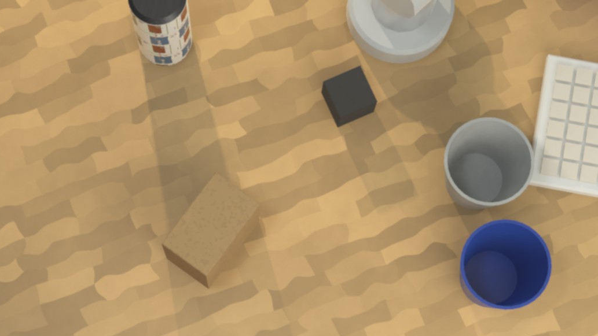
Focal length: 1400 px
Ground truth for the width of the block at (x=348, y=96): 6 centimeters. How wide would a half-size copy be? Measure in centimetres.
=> 3
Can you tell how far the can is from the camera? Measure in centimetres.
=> 171
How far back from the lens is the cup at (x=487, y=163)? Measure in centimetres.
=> 184
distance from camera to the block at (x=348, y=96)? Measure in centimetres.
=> 180
